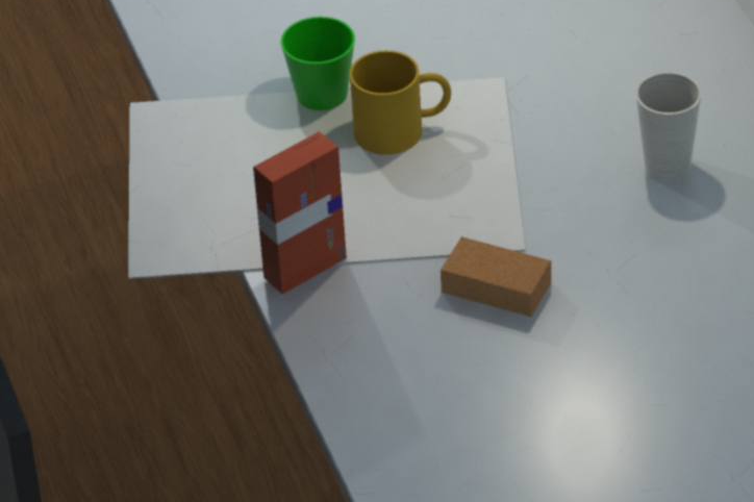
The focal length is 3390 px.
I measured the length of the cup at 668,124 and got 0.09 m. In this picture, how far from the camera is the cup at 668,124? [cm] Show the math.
Physical size ≈ 9.0 cm, as given
Opposite edges: (668, 72), (668, 182)
Apparent size = 182 - 72 = 110 px
Depth = focal length × physical size / apparent size = 3390 × 9.0 / 110 = 277.4 cm
